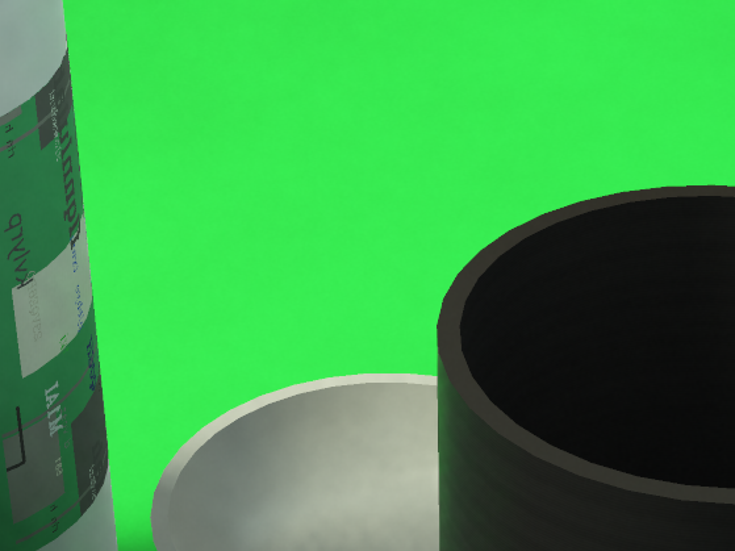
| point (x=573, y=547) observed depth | 31.6 cm |
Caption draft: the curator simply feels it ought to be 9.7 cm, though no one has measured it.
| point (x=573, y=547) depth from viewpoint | 31.6 cm |
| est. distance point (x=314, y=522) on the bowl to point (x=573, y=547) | 15 cm |
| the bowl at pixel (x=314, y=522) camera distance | 46.2 cm |
